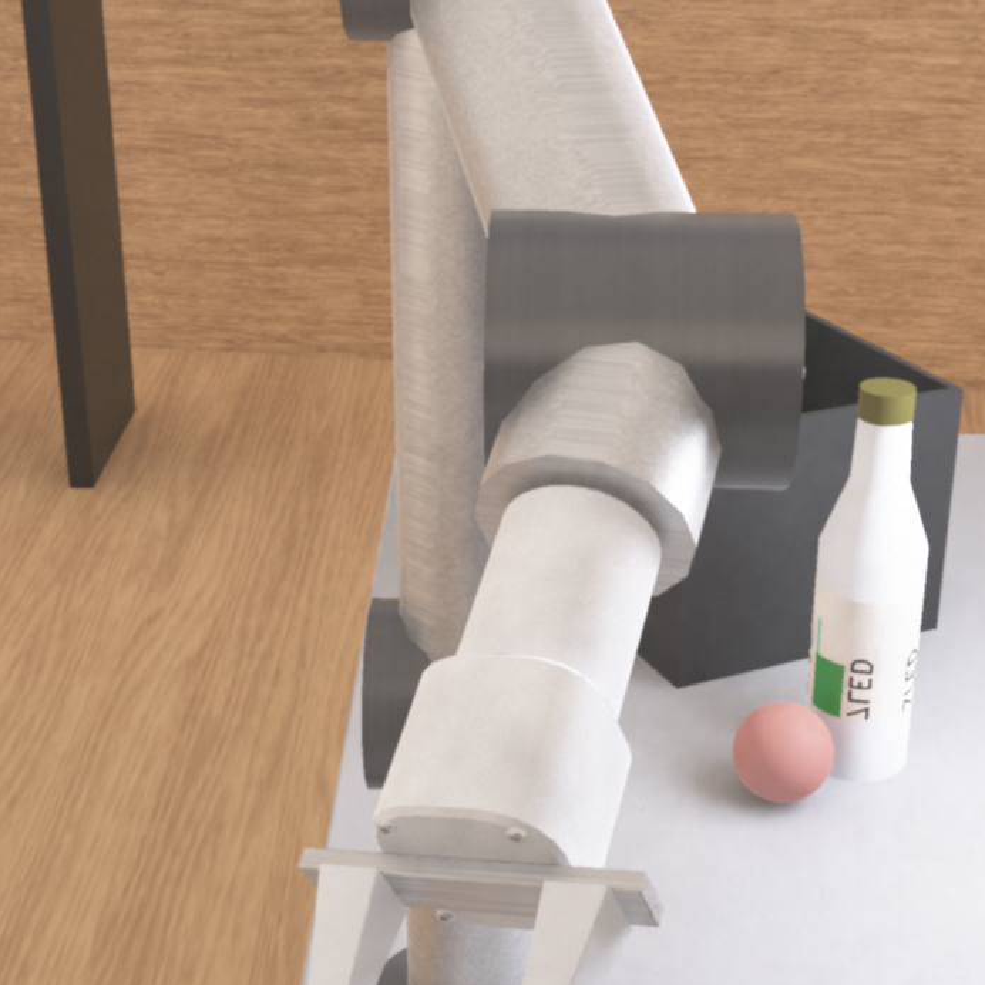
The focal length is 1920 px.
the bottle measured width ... 0.058 m
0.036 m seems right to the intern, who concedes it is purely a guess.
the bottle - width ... 0.058 m
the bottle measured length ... 0.237 m
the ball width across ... 0.056 m
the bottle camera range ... 1.063 m
